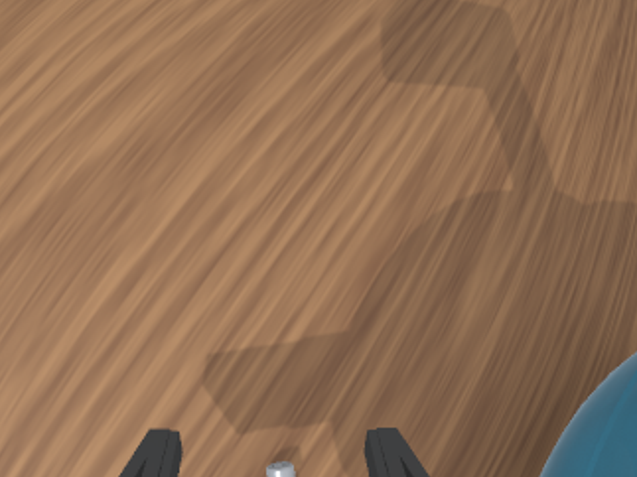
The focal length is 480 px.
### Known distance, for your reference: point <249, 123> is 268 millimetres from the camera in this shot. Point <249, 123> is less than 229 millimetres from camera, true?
no

